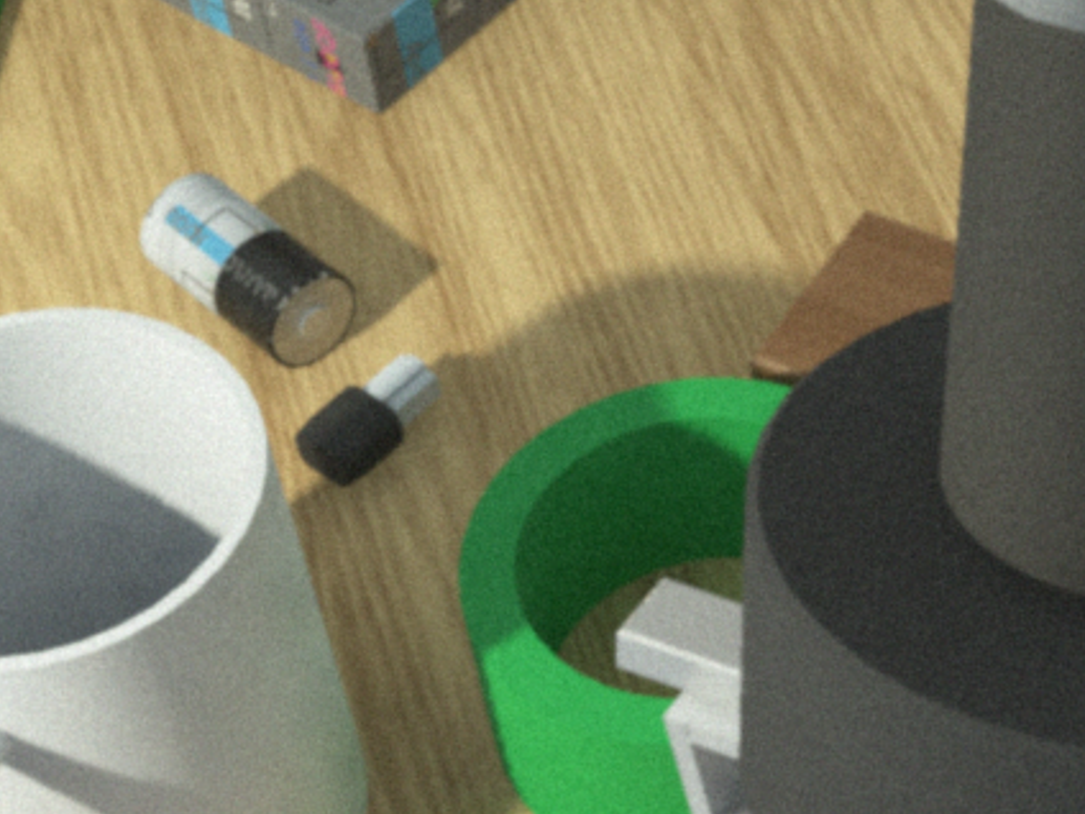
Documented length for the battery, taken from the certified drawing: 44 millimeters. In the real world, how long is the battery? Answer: 44 millimeters
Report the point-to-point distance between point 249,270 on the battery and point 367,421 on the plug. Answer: 39 millimeters
